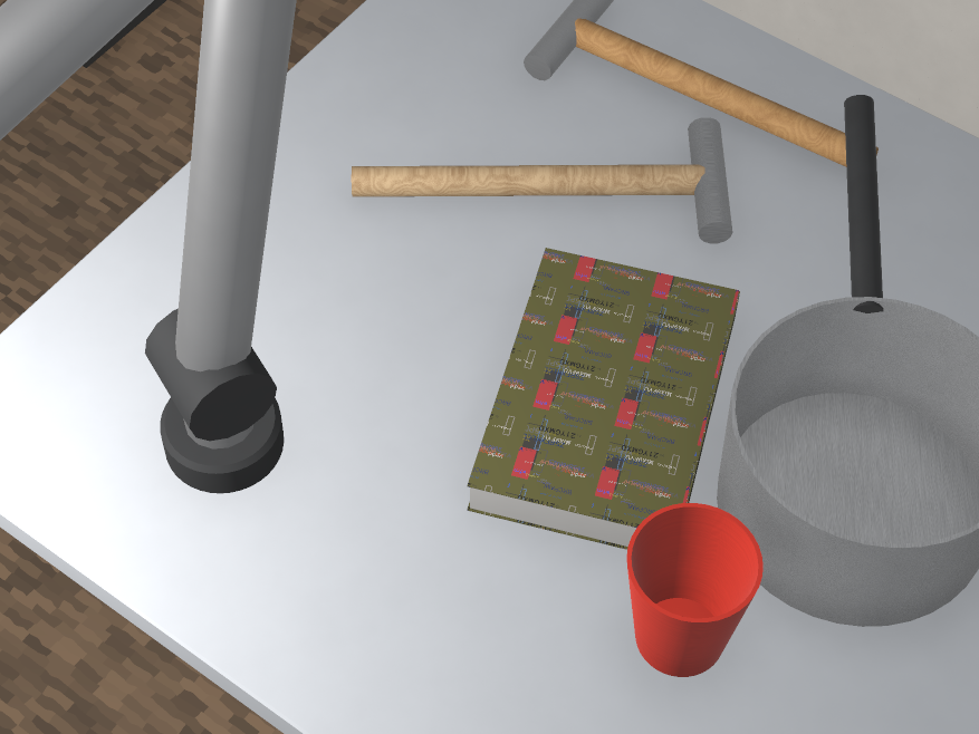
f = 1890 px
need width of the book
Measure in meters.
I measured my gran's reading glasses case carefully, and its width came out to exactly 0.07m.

0.15m.

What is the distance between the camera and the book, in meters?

1.37m.

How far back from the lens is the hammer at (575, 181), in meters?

1.5m.

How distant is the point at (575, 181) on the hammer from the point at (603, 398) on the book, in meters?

0.22m.

